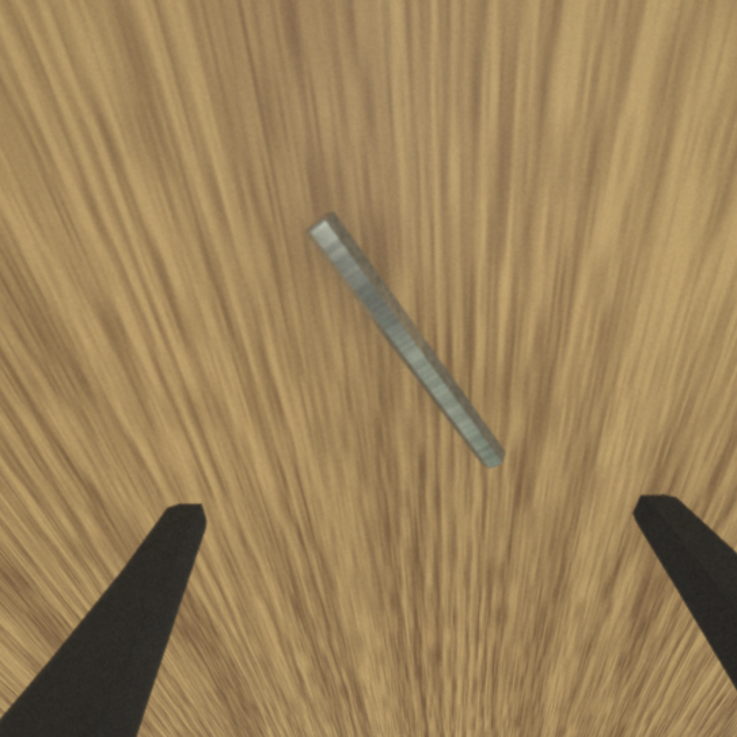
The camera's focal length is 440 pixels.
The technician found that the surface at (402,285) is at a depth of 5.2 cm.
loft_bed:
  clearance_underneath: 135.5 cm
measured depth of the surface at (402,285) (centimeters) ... 5.2
